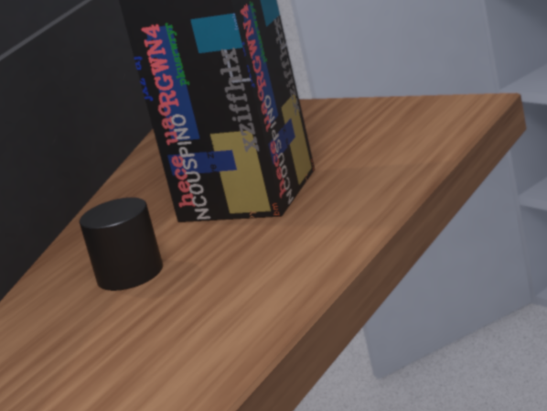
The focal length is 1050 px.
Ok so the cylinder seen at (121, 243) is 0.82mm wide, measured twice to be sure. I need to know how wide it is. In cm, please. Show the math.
0.82mm can't be right, so I'll go by the picture.
Depth ≈ 57.1 cm
Edge pixels: (89, 253), (155, 234)
Span in the image = √((155 − 89)² + (253 − 234)²) = 69 px
Real span = depth × span in the image / focal length = 57.1 × 69 / 1050 = 3.8 cm
